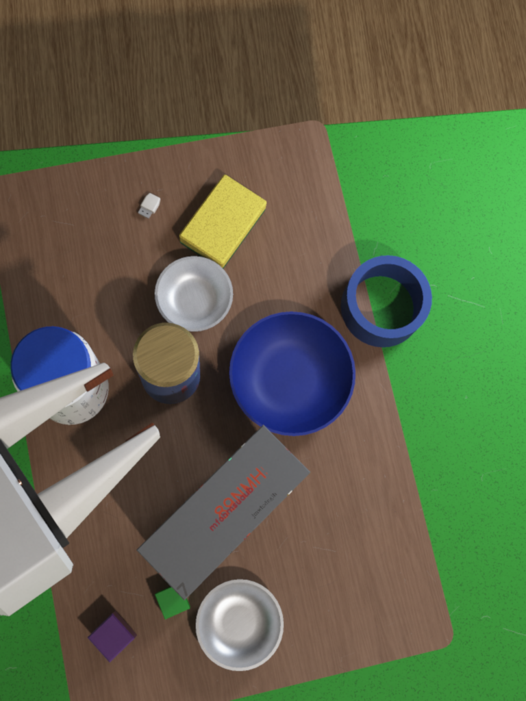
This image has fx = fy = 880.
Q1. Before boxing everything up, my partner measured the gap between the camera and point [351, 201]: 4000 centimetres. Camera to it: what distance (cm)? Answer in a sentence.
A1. About 105.8 centimetres, going by the photo. Is 4000 centimetres a typo?

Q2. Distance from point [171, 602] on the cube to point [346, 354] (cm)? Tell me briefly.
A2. About 32.7 centimetres.

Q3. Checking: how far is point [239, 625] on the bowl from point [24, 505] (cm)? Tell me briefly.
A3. Approximately 40.7 centimetres.

